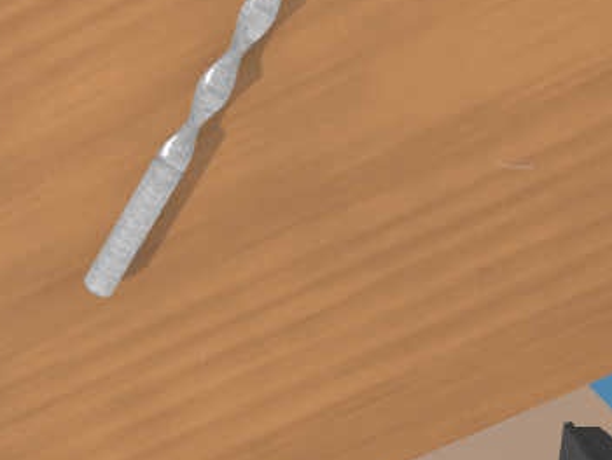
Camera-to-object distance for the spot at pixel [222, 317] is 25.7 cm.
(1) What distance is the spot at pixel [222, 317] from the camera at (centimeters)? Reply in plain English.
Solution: 25.7 cm.
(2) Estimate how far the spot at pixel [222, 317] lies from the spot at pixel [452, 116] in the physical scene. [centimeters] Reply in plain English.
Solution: I get 8.3 cm.
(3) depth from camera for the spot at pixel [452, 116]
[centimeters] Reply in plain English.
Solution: 24.6 cm from the camera.
